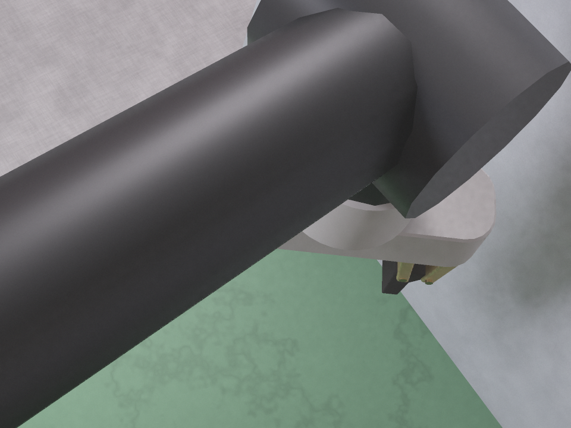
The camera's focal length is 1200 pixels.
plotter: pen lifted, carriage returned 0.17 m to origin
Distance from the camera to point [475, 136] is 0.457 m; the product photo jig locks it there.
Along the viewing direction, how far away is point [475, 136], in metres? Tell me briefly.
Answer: The range from the camera to point [475, 136] is 0.457 m.
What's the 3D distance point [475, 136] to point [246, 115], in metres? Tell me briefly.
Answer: A straight line from point [475, 136] to point [246, 115] would be 0.097 m long.
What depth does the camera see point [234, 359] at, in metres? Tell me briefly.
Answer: The distance from the camera to point [234, 359] is 0.882 m.
